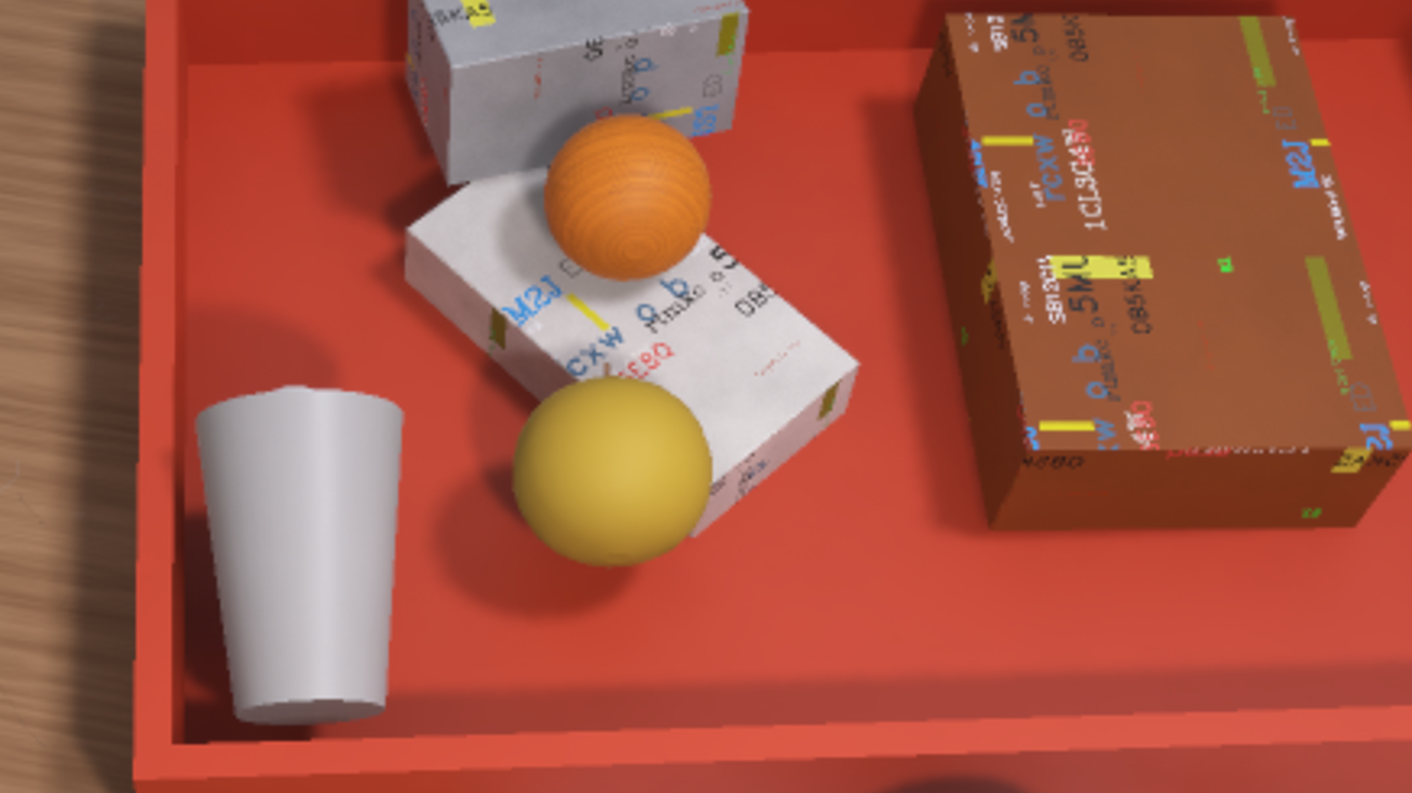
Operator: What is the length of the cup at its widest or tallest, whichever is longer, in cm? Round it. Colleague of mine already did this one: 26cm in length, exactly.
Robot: 26cm
